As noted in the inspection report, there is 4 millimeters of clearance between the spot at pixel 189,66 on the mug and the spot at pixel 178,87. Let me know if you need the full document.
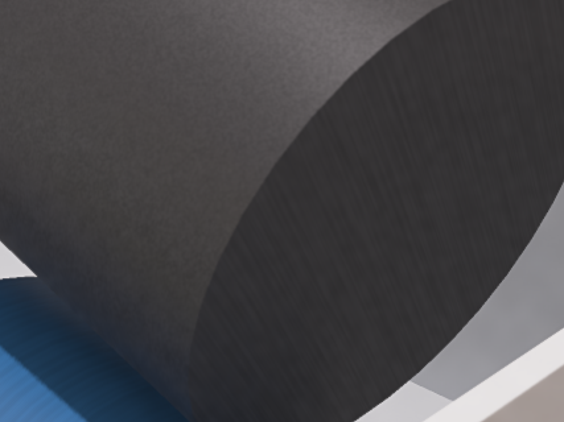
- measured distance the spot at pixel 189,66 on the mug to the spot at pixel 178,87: 4 millimeters
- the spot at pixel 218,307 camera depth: 286 millimeters
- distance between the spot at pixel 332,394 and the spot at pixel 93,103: 84 millimeters
